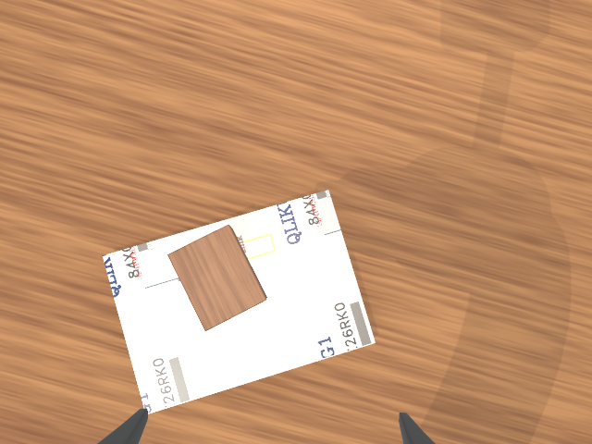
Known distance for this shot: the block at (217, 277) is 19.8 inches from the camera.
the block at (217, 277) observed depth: 19.8 inches
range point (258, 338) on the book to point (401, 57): 13.3 inches
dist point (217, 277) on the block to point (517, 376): 13.2 inches
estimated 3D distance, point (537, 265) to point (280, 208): 11.1 inches
